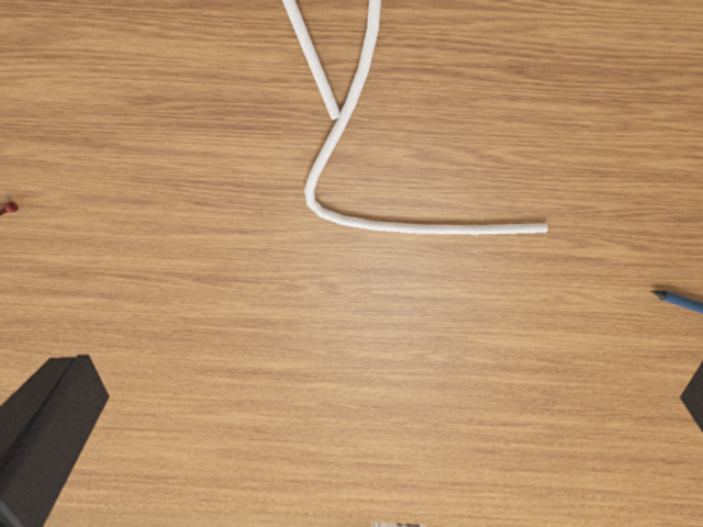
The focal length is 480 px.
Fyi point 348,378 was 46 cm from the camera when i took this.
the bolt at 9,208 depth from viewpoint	34 cm
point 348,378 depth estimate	46 cm
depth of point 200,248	36.7 cm
